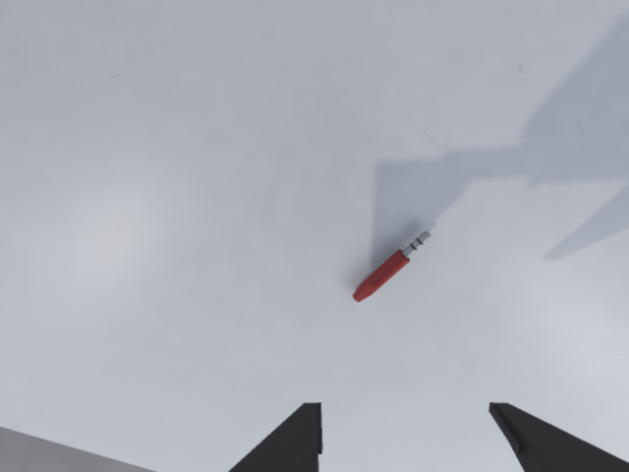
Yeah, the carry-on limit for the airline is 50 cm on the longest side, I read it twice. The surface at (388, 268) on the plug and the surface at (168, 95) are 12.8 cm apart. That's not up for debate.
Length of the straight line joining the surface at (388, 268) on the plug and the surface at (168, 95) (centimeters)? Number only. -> 12.8
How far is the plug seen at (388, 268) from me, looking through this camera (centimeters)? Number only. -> 19.6
